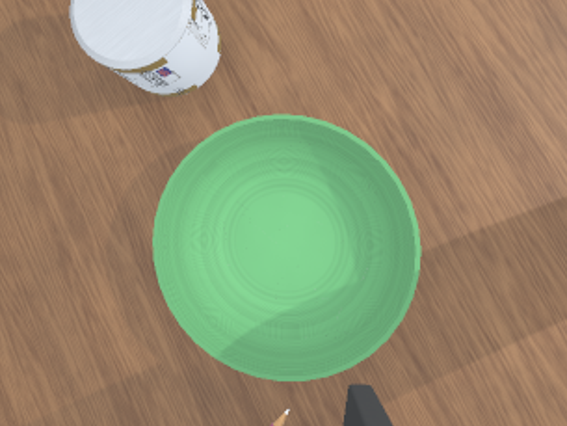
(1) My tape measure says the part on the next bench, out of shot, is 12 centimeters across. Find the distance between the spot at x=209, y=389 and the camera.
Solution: 46.1 centimeters.
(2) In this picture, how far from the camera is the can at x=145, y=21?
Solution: 34.8 centimeters.
